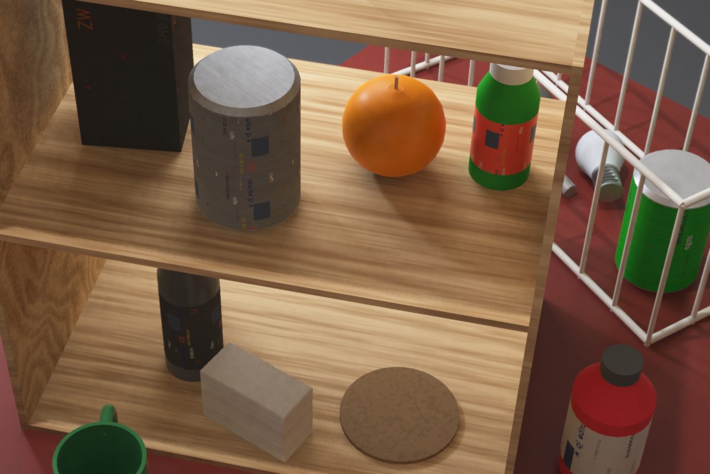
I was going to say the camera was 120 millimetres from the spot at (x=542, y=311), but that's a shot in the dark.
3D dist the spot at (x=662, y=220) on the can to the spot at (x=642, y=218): 19 millimetres
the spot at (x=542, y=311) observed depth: 1246 millimetres
